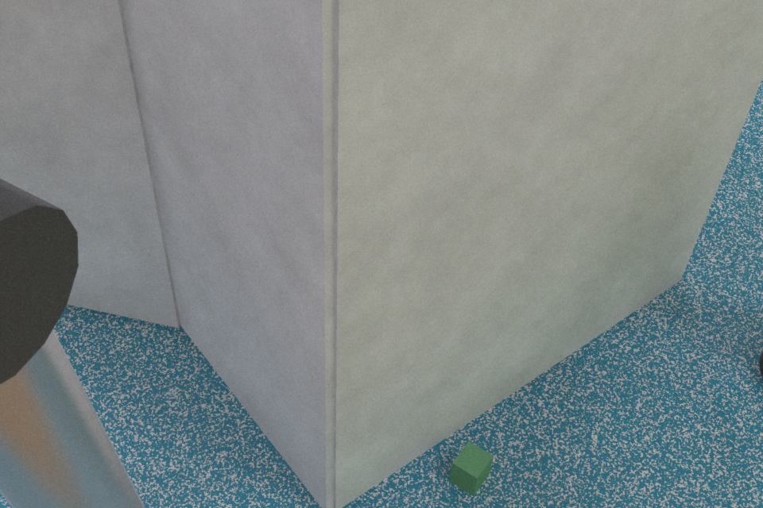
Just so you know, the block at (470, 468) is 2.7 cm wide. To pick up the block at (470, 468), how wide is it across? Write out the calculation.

Actual size ≈ 2.7 cm (as stated)
No estimate is needed, so the answer is 2.7 cm.
